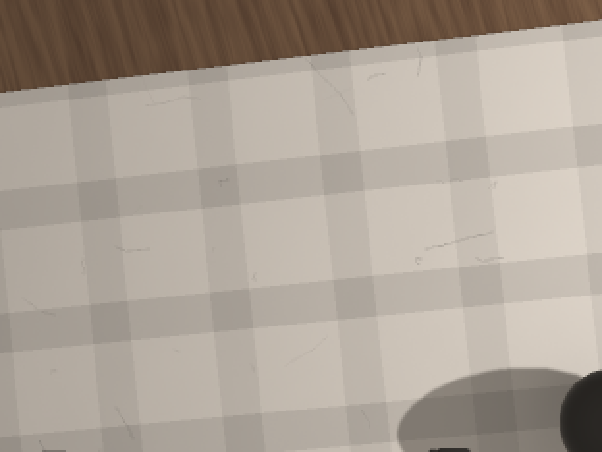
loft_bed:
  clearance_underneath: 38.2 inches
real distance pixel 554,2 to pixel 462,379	5.4 inches
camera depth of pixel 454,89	9.3 inches
